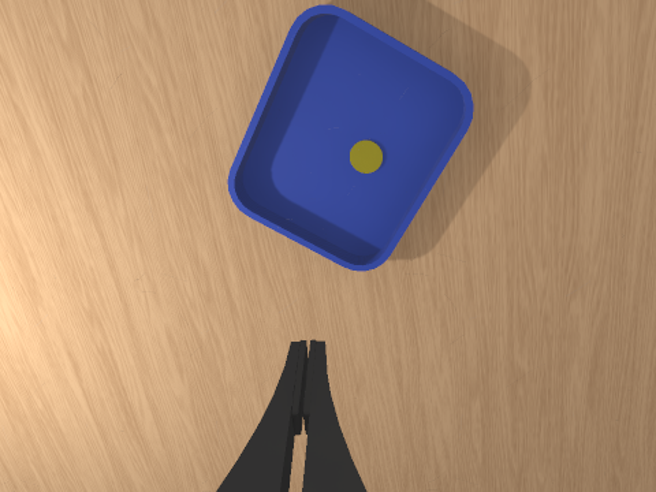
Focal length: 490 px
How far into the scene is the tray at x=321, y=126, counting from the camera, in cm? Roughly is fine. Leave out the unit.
38

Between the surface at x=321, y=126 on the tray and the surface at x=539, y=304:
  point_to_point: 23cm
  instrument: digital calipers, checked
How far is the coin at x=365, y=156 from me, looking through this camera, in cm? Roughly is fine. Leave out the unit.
37

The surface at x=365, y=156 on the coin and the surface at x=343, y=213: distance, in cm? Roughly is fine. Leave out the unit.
5

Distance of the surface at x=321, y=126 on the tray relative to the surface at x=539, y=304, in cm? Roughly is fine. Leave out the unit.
23

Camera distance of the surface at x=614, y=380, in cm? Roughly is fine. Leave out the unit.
41

